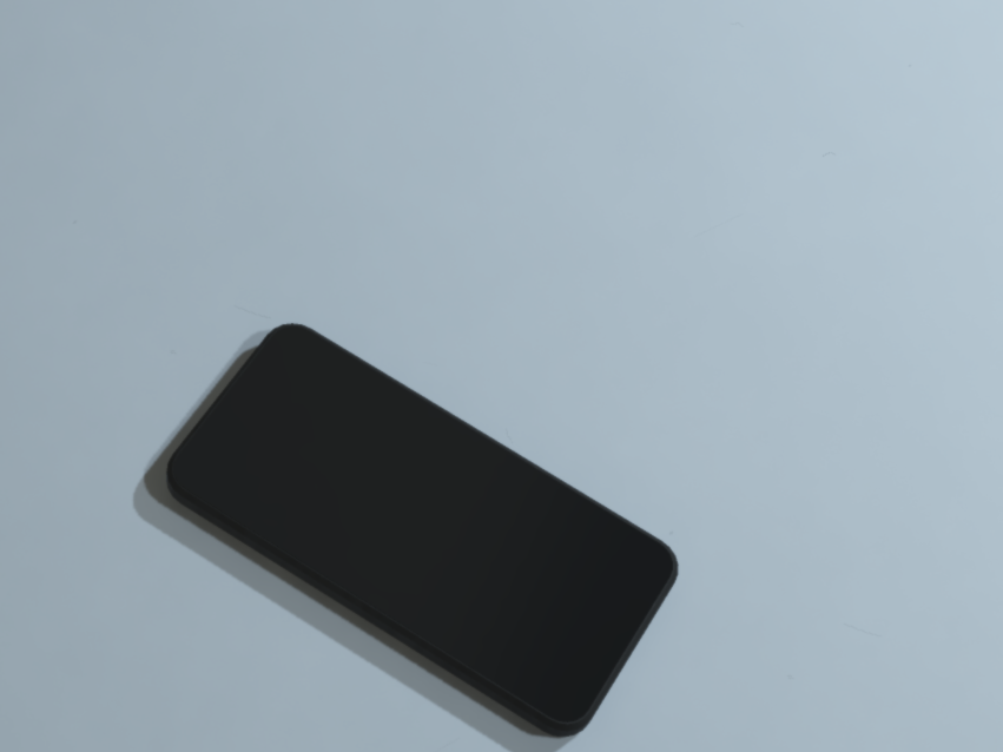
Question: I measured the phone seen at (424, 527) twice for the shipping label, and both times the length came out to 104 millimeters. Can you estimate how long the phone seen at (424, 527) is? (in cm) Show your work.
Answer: True size = 10.4 cm, as given
There's nothing to calculate: the length is 10.4 cm.
